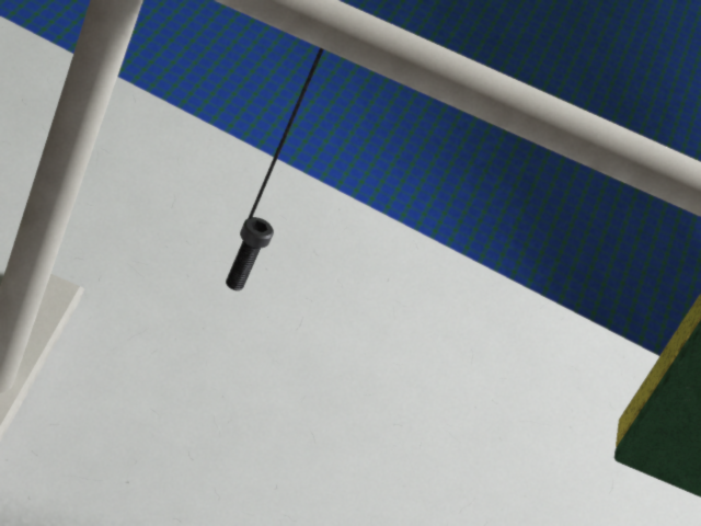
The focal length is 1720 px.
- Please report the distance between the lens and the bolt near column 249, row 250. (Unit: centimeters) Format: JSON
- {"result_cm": 67.6}
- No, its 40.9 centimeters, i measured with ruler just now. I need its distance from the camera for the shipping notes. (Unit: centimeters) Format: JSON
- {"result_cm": 40.9}
